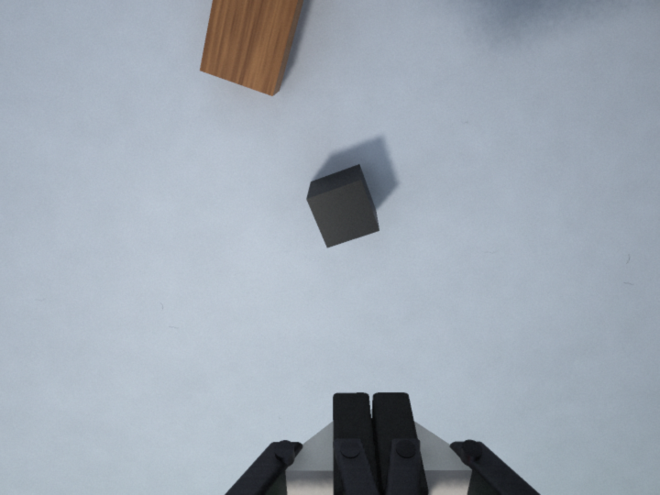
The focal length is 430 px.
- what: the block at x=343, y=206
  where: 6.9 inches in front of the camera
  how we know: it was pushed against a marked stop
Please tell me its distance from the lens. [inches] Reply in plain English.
That's 6.9 inches.

